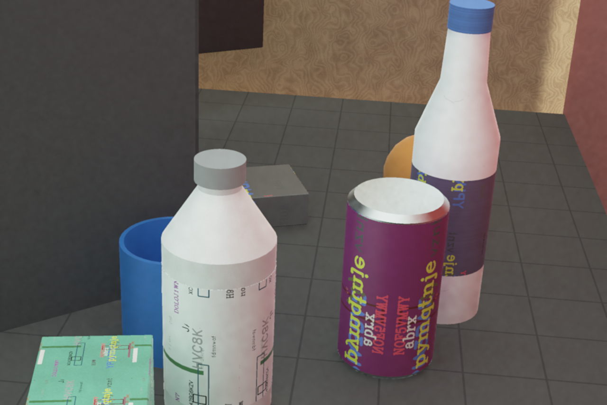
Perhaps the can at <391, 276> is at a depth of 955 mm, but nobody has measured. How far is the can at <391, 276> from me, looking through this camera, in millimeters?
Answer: 642
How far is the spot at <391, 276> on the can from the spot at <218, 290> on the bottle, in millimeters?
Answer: 121
